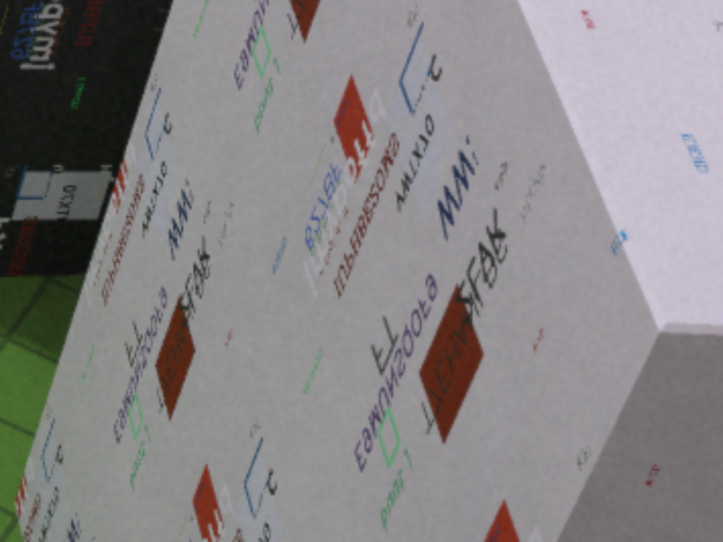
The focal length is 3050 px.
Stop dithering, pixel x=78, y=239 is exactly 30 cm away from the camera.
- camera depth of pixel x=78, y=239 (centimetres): 30
